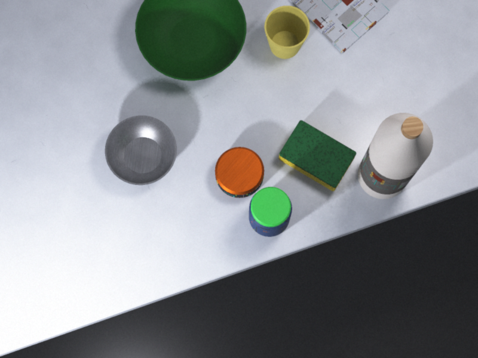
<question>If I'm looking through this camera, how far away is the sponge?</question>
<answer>The z-distance from the camera to the sponge is 1.71 m.</answer>
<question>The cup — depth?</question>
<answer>The cup is at a depth of 1.79 m.</answer>
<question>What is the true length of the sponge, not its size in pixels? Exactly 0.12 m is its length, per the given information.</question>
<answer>The true length of the sponge, not its pixel size, is 0.12 m.</answer>
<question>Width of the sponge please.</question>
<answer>The span of the sponge from edge to edge is 0.08 m.</answer>
